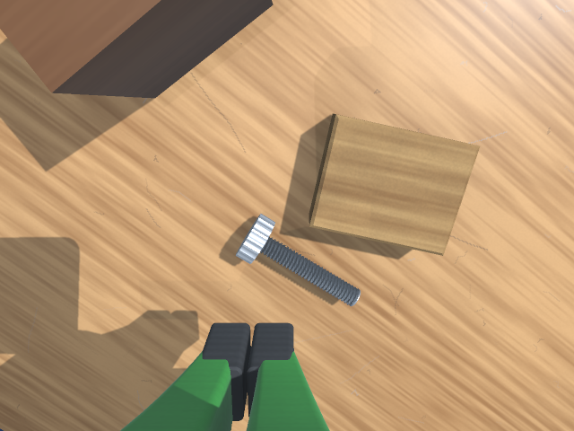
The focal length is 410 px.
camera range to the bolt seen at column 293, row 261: 0.158m
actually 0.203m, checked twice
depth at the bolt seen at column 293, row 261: 0.203m
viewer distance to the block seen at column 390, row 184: 0.18m
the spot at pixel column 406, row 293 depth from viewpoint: 0.222m
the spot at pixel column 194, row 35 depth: 0.155m
